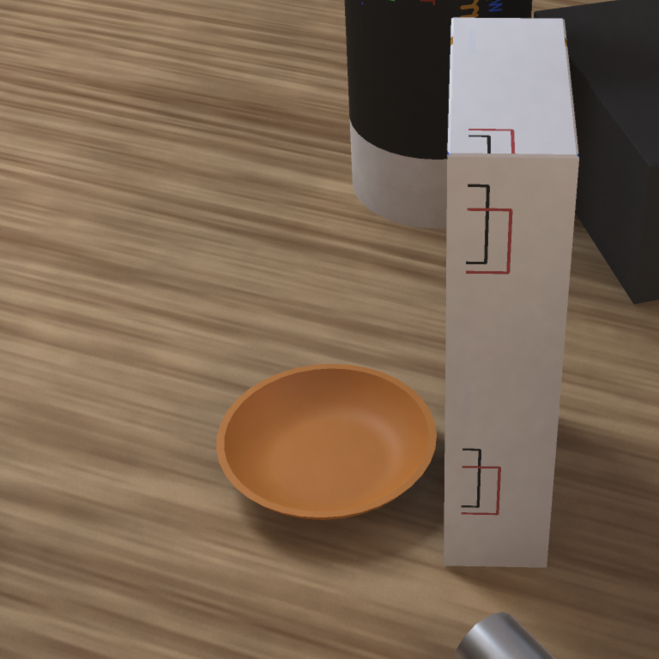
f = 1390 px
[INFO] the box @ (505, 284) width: 38 mm.
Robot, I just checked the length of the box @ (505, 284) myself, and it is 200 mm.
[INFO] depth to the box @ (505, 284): 438 mm.
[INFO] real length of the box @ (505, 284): 200 mm.
